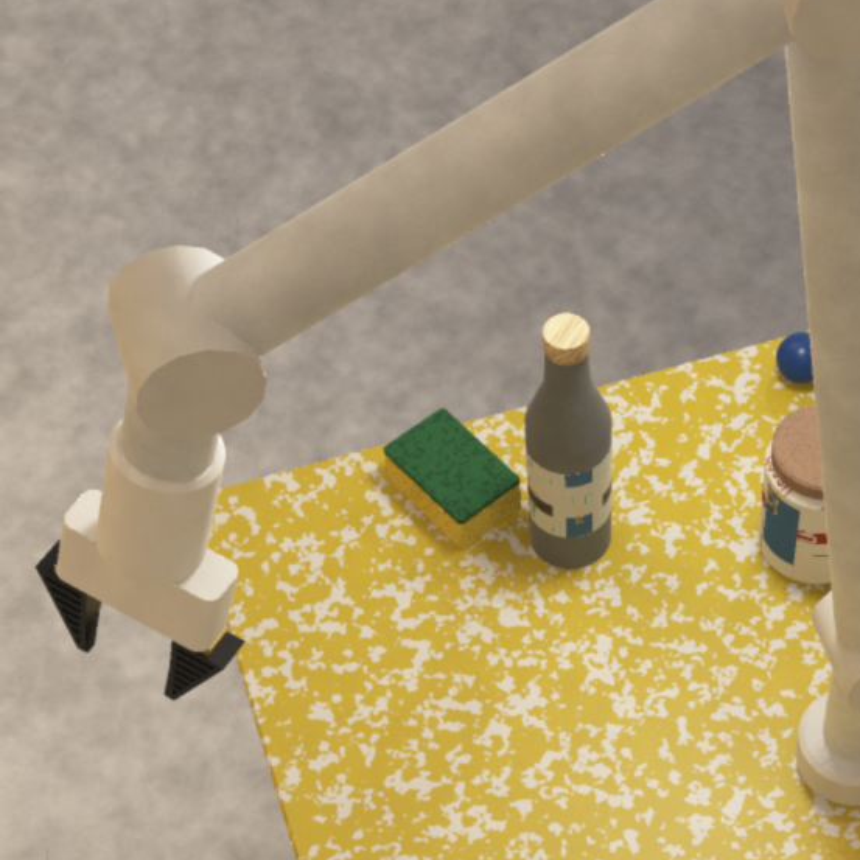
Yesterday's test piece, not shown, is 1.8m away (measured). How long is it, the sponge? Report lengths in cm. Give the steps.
Distance from the camera ≈ 166.8 cm
Endpoints: (406, 433), (500, 522)
Span in pixels = √((500 - 406)² + (522 - 433)²) = 129 px
Focal length ≈ 2270 px
True span = distance from the camera · span in pixels / focal length = 166.8 · 129 / 2270 = 9.5 cm
